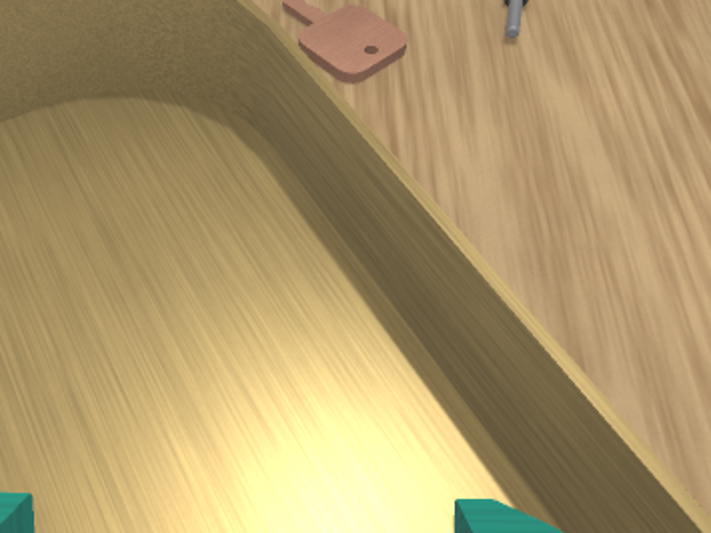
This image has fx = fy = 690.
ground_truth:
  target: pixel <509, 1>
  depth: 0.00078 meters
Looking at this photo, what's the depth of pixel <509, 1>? It looks closer to 0.225 meters, so I'd double-check that 0.00078 meters.
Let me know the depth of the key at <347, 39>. roughly 0.211 meters
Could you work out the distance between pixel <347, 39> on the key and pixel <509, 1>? roughly 0.054 meters
